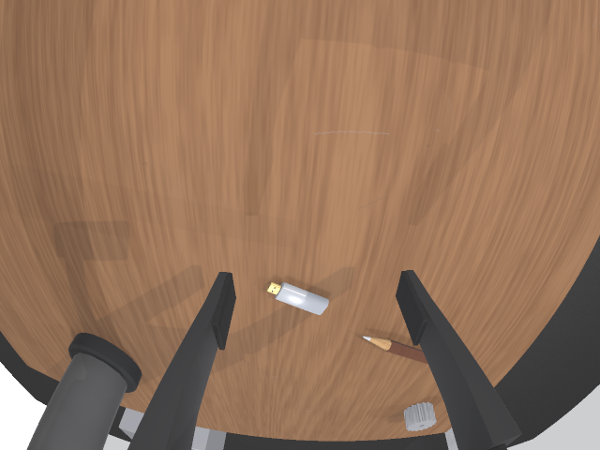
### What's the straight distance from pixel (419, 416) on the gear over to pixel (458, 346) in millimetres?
248mm.

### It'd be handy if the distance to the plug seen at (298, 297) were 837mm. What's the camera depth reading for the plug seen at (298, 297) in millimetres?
184mm.

